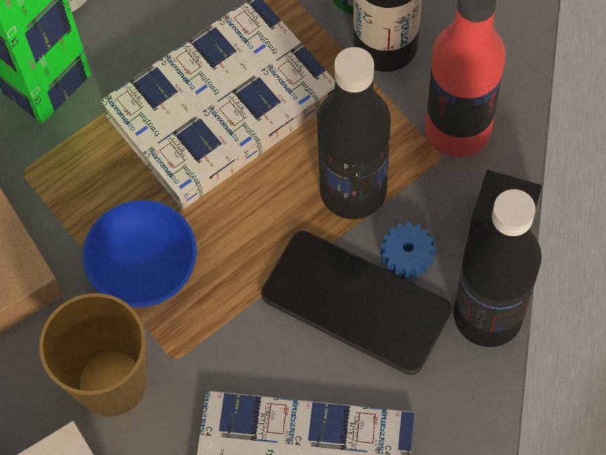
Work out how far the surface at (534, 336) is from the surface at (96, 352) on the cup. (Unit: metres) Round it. 1.1m
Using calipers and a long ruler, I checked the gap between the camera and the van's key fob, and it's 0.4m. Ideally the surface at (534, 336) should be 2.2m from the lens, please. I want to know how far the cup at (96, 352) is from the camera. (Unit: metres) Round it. 1.3m
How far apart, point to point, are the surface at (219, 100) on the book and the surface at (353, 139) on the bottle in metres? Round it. 0.2m
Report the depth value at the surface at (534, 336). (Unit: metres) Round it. 2.3m
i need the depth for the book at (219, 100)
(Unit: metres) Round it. 1.4m
